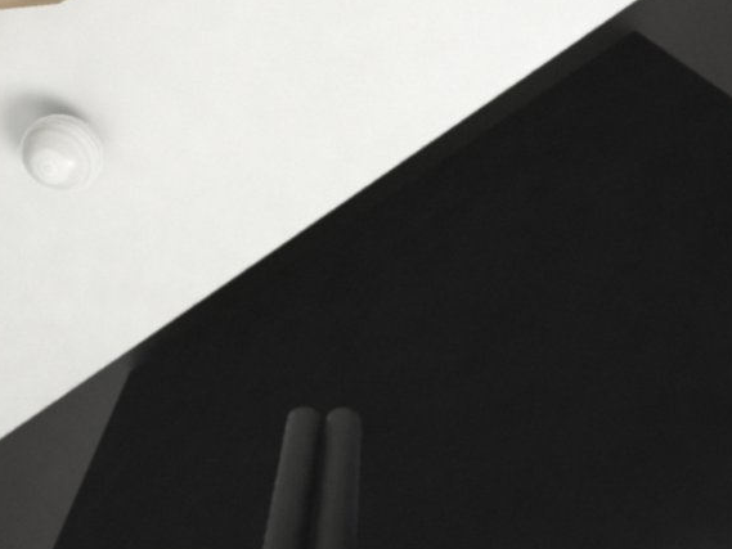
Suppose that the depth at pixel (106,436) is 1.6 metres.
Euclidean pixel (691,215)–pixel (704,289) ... 0.141 metres
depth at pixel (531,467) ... 0.771 metres
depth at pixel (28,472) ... 1.997 metres
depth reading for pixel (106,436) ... 1.6 metres
